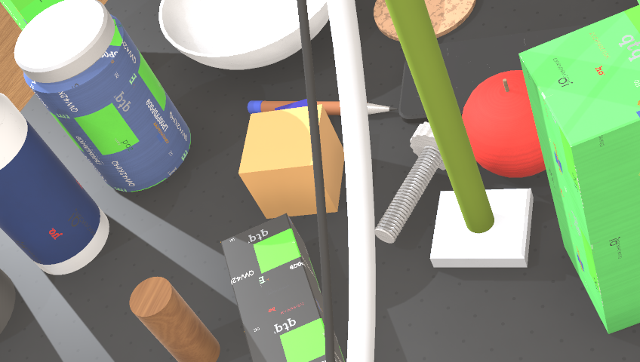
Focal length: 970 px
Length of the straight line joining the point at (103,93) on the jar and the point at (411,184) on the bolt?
About 23 cm, straight-line.
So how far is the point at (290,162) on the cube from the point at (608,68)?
Somewhere around 26.3 cm.
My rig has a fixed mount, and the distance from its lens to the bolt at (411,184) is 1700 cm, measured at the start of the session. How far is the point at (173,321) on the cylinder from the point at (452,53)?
Close to 30.5 cm.
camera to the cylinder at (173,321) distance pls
Close to 61.4 cm.
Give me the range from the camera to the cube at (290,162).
I'd estimate 67.4 cm.
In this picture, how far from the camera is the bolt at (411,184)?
Roughly 66.7 cm. The 1700 cm figure must have the wrong number or unit.
